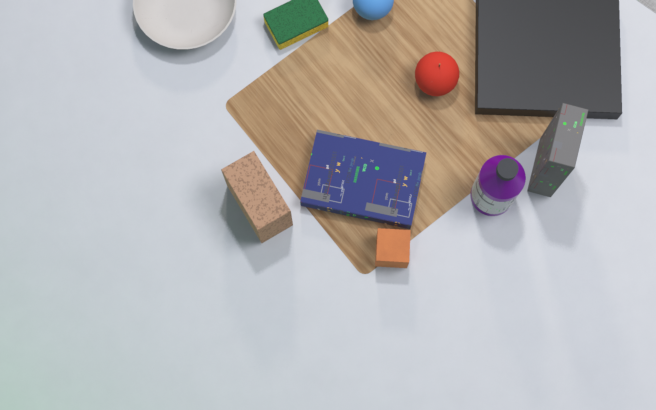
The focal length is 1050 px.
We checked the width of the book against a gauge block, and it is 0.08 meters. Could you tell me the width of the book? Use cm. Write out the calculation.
Actual size ≈ 8.0 cm (given)
So the width is 8.0 cm.
